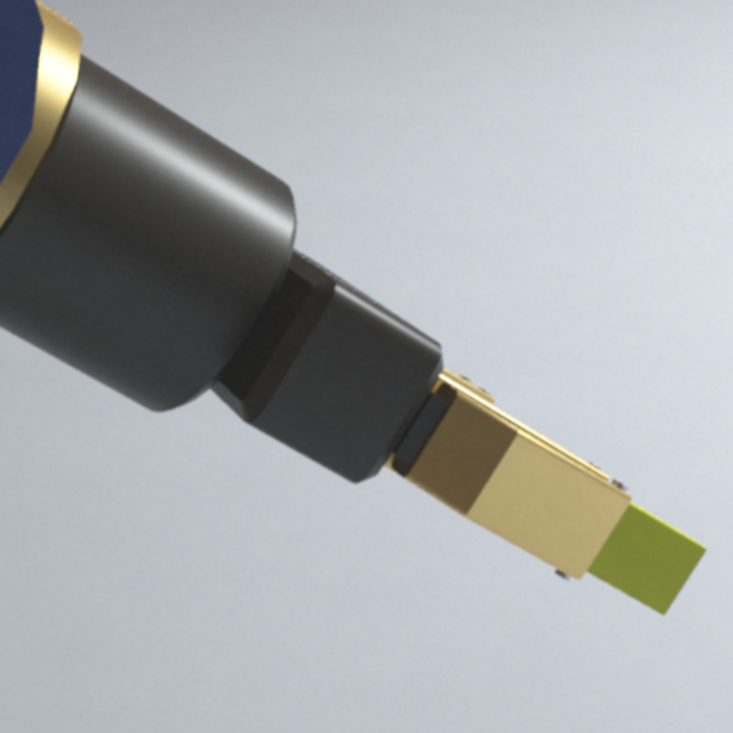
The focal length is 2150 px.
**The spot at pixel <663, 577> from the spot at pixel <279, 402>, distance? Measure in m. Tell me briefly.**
Around 0.13 meters, point to point.

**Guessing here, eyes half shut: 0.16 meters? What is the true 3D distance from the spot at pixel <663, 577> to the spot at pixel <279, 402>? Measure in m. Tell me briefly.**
About 0.13 meters apart.

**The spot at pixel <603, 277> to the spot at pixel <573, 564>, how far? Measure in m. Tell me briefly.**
Looks like 0.596 meters.

